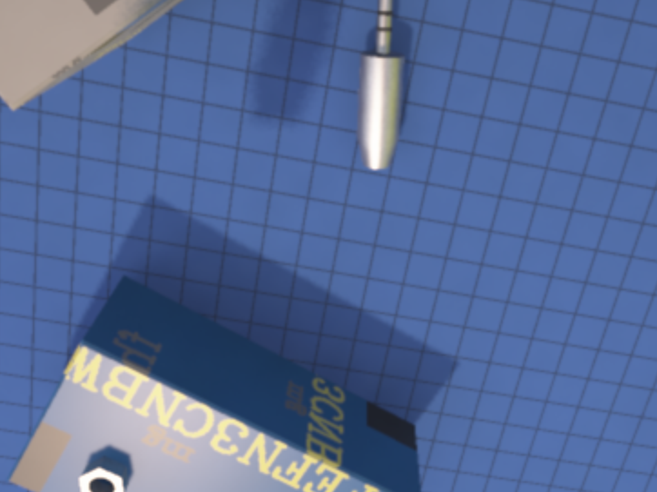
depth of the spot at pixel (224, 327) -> 22.5 centimeters, roughly.
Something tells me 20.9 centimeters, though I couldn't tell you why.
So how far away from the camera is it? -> Looks like 22.5 centimeters.
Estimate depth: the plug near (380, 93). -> About 18.9 centimeters from the camera.
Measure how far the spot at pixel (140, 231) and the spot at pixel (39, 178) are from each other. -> That's roughly 2.8 centimeters.
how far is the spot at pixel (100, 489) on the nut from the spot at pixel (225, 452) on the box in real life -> The distance is about 3.2 centimeters.
